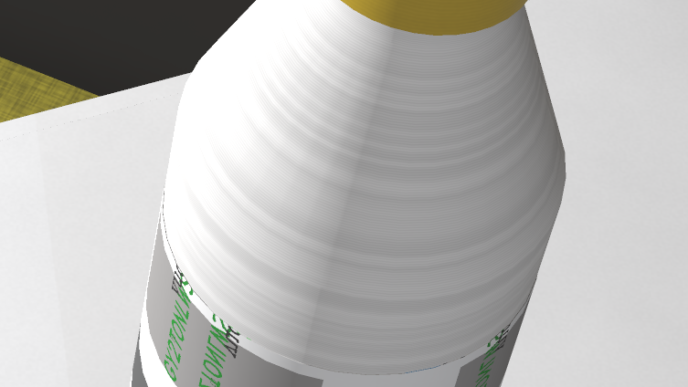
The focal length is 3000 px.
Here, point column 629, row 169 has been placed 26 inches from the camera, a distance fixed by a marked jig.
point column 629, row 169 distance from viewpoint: 26 inches
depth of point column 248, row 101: 18 inches
